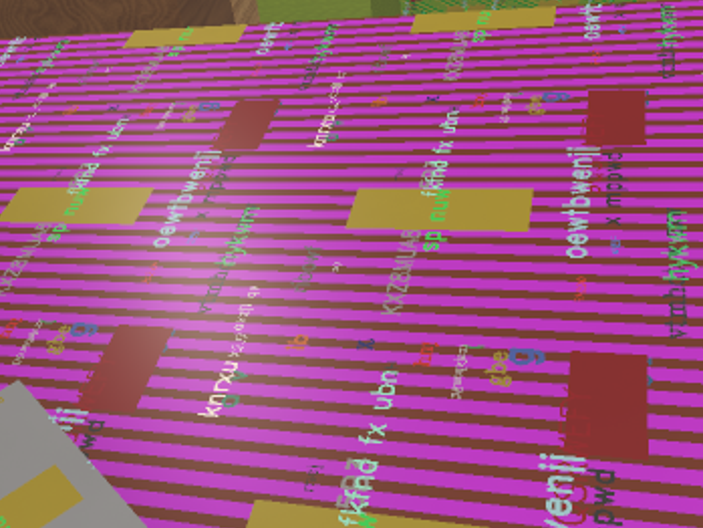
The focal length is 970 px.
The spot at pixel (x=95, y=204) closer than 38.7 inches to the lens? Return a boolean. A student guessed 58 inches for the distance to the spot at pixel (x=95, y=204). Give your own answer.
True
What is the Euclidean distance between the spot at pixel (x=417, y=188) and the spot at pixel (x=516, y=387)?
As the crow flies, the spot at pixel (x=417, y=188) to the spot at pixel (x=516, y=387) is 5.4 inches.
